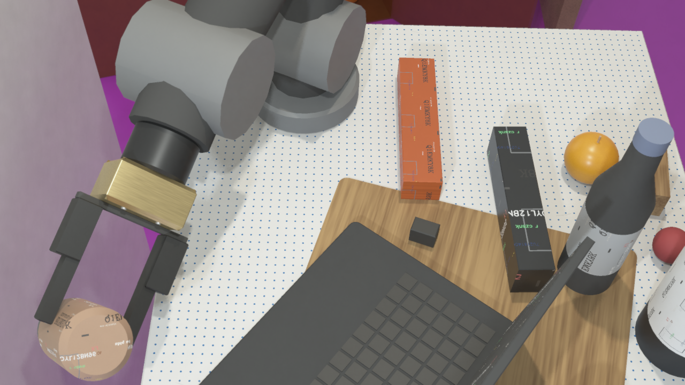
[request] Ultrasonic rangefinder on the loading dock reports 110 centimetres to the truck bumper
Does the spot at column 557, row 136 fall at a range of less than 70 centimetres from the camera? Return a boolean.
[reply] false
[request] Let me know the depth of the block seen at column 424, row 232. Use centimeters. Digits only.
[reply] 89
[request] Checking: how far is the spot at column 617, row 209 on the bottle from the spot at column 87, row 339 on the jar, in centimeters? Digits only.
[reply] 48
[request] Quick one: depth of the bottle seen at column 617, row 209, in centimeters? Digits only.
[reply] 77
